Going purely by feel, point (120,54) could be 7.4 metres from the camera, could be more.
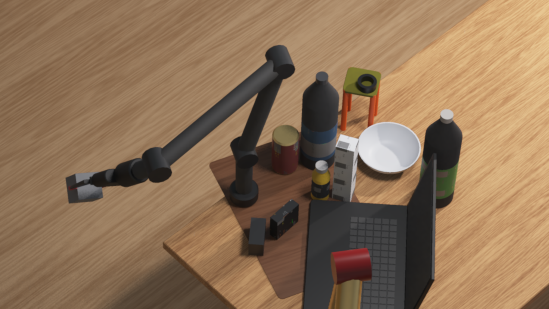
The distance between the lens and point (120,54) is 5.57 metres.
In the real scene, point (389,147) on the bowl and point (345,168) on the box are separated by 0.24 metres, point to point.
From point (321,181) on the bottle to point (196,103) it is 1.14 metres.
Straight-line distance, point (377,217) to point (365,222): 0.03 metres.
